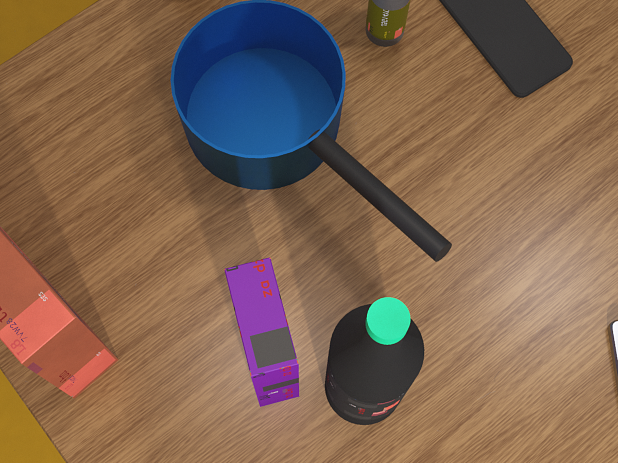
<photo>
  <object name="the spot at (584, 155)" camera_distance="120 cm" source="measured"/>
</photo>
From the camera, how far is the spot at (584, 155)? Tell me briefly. Using the given value, 120 cm.
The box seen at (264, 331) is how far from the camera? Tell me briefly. The depth is 92.3 cm.
